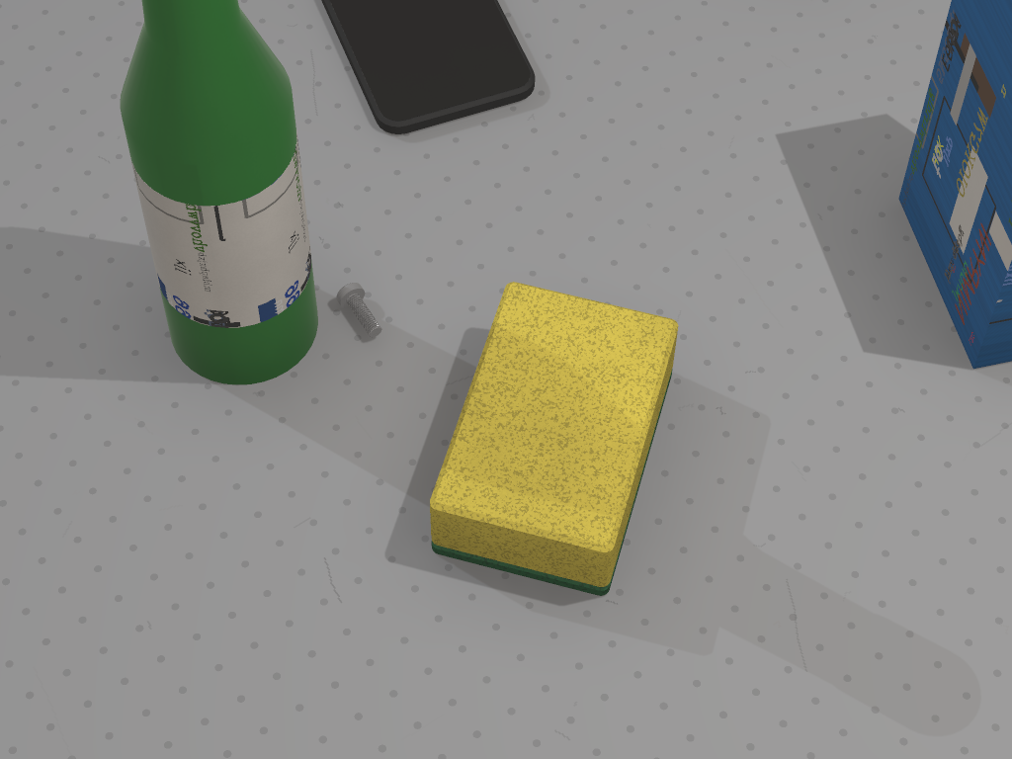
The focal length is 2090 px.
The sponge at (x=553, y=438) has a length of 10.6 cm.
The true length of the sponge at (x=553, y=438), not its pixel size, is 10.6 cm.
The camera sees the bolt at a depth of 80.6 cm.
